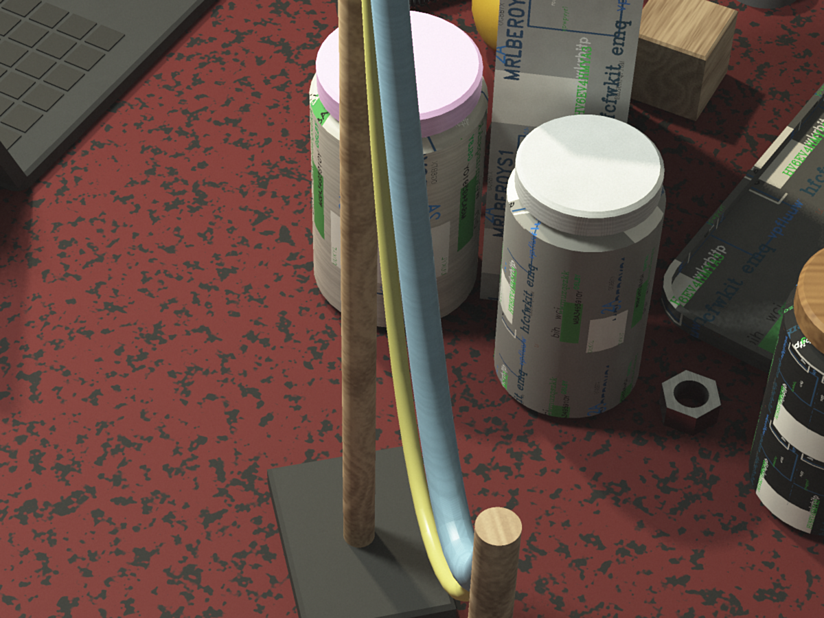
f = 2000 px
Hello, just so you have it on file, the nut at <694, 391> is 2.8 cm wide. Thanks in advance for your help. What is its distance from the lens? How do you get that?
Real span = 2.8 cm (as stated)
Edges: (661, 392), (718, 413)
Apparent span = sqrt((718 - 661)^2 + (413 - 392)^2) = 61 px
Depth = focal length * real span / apparent span = 2000 * 2.8 / 61 = 91.8 cm
